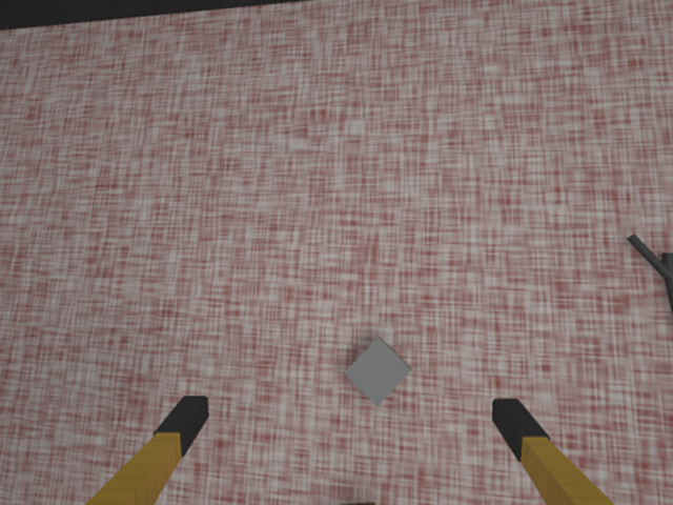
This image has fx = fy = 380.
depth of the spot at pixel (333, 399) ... 29.8 cm
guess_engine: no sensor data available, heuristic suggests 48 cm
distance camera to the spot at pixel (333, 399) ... 29.8 cm
